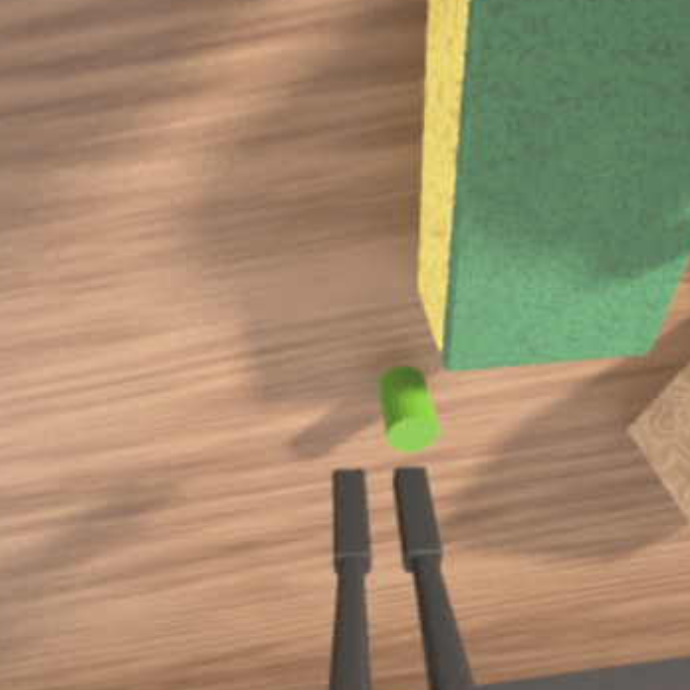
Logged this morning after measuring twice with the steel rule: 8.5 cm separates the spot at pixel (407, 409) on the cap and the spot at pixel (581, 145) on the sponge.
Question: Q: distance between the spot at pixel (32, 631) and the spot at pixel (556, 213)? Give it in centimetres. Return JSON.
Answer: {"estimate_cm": 31.2}

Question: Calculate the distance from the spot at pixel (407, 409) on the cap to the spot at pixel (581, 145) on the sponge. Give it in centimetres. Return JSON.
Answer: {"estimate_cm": 8.5}

